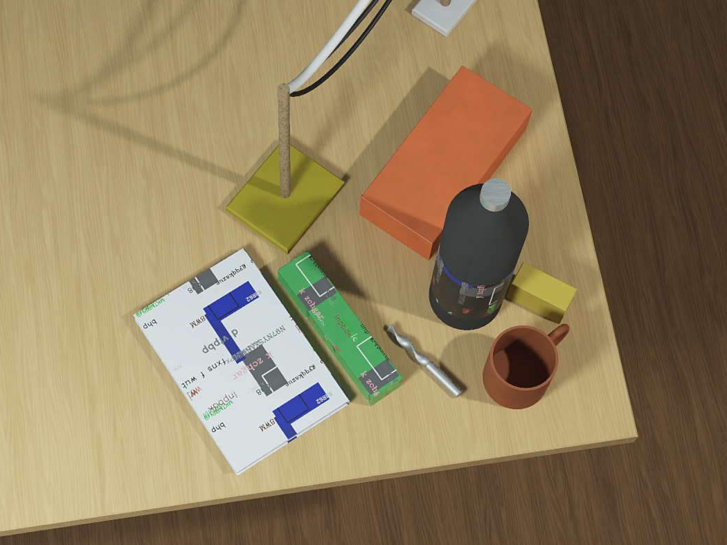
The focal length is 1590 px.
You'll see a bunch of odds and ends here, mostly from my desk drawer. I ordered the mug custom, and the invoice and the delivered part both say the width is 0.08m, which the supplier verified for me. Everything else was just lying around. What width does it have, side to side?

0.08m.

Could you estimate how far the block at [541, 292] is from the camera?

About 1.84m.

